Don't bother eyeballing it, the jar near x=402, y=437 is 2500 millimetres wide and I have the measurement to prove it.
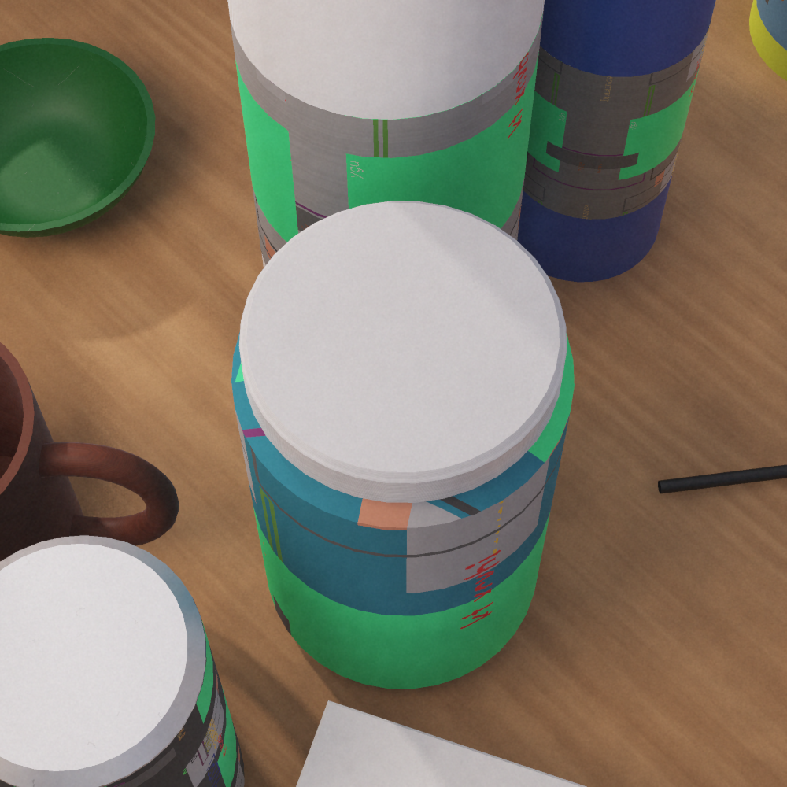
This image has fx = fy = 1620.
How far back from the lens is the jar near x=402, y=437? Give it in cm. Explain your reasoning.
2500 millimetres can't be right, so I'll go by the picture.
Physical size ≈ 8.6 cm
Opposite edges: (235, 411), (556, 475)
Size in pixels = √((556 - 235)² + (475 - 411)²) = 327 px
Distance from the camera = focal length · physical size / size in pixels = 1620 · 8.6 / 327 = 42.6 cm
